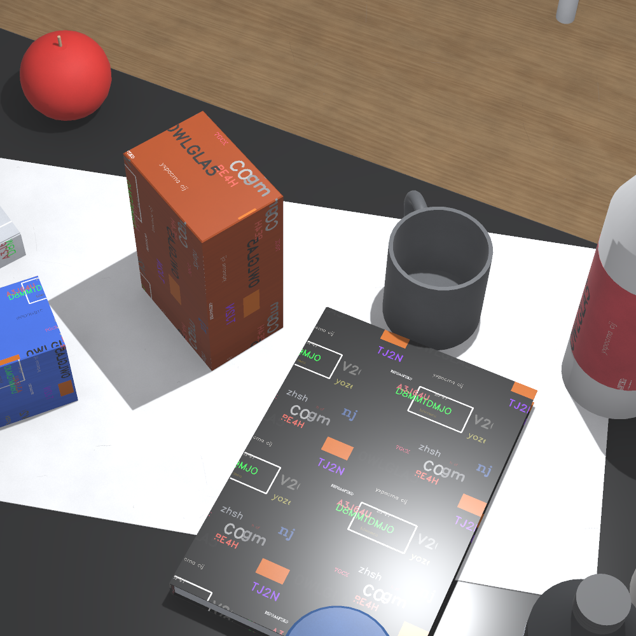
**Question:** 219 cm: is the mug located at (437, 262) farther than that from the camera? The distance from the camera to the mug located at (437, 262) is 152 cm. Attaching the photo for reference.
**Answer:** no

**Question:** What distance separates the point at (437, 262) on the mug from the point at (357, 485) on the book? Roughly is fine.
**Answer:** It comes to 28 cm.

